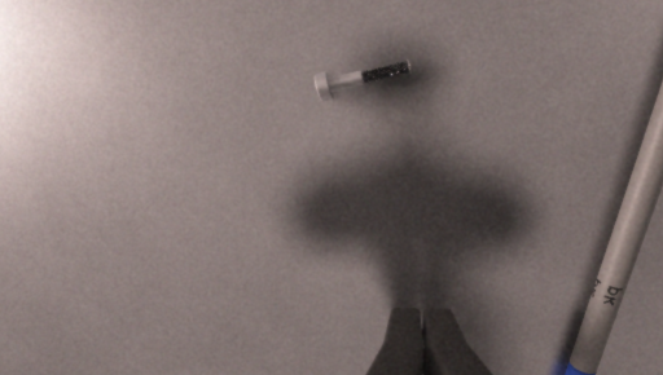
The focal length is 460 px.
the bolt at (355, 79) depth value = 131 millimeters
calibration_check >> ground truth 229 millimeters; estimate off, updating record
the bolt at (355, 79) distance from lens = 229 millimeters
